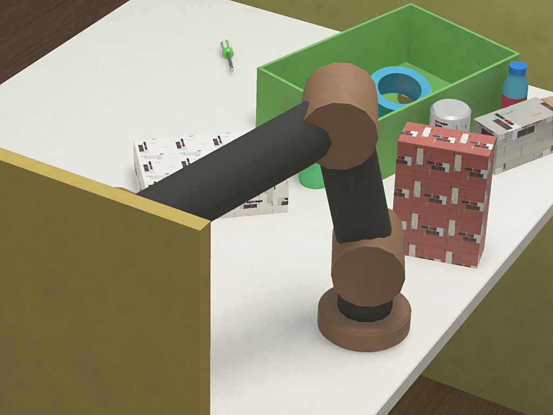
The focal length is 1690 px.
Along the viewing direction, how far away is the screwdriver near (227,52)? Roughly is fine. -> 3.1 m
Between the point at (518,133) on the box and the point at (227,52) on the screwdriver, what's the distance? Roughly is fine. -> 0.6 m
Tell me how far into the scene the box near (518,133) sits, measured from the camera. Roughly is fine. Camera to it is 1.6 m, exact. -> 1.6 m
